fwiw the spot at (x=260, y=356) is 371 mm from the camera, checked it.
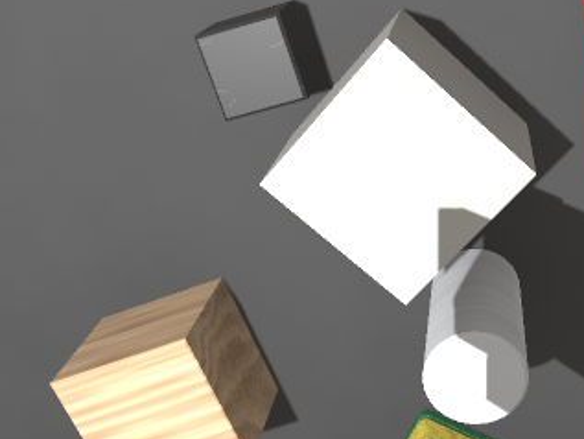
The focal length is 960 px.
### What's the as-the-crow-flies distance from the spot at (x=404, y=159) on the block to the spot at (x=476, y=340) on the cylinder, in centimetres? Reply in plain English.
Straight line: 5.8 cm.

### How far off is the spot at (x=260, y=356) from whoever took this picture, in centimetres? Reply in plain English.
The camera is 37.1 cm from the spot at (x=260, y=356).

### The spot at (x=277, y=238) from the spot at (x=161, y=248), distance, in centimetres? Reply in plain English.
It comes to 4.3 cm.

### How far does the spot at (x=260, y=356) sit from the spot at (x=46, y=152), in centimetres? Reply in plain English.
10.6 cm

